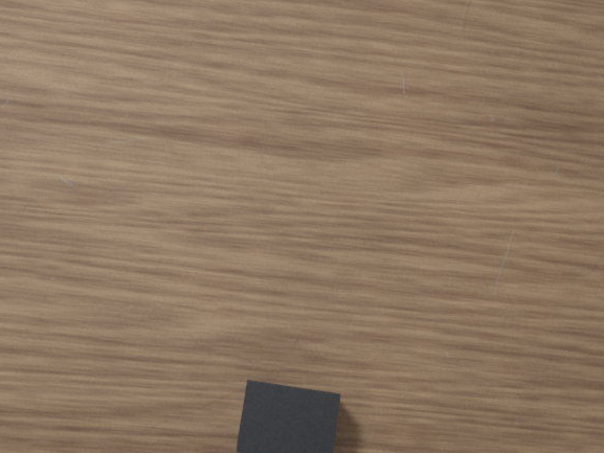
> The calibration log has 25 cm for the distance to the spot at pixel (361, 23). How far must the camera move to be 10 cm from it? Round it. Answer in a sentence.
It works out to 15 cm.
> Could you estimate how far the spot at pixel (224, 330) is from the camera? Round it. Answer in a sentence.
The z-distance from the camera to the spot at pixel (224, 330) is 22 cm.
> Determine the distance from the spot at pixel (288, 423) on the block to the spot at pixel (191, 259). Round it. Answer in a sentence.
In the real scene, the spot at pixel (288, 423) on the block and the spot at pixel (191, 259) are separated by 7 cm, point to point.
